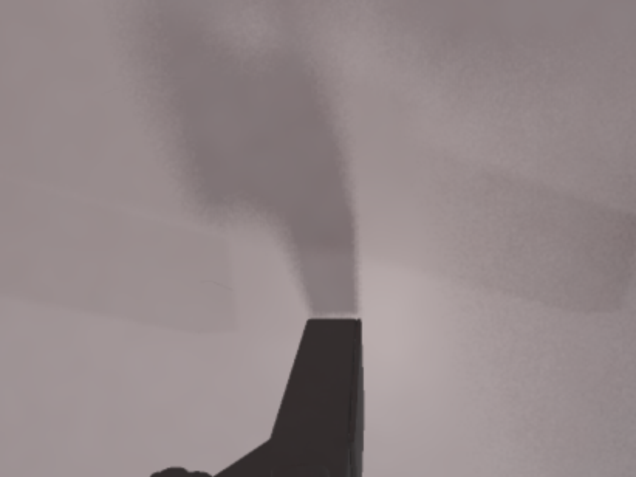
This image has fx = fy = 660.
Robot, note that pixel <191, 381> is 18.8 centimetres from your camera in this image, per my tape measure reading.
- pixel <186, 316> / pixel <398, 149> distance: 7.2 centimetres
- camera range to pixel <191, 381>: 18.8 centimetres
